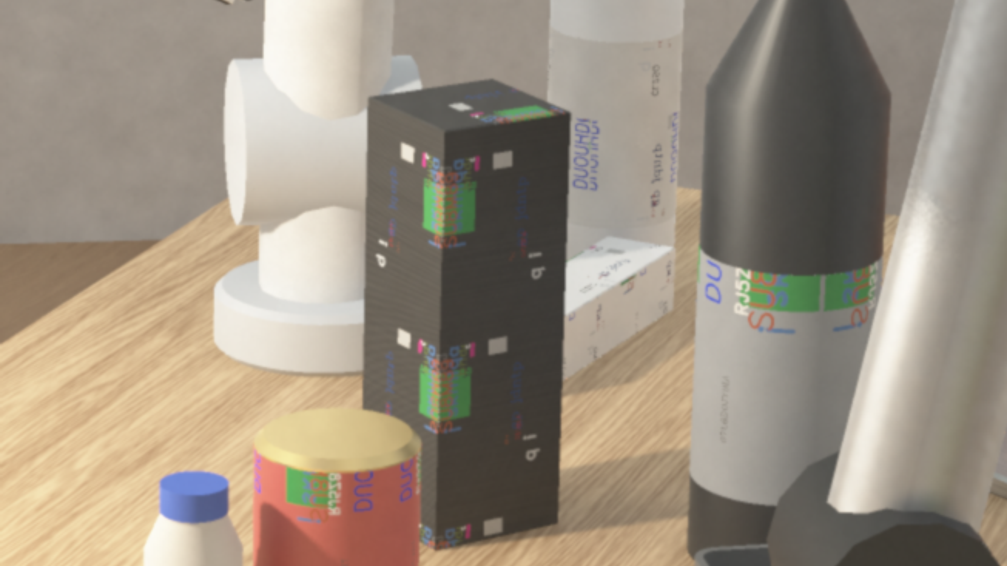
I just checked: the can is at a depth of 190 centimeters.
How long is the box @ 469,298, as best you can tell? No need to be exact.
23 centimeters end to end.
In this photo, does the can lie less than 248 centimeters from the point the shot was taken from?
Yep
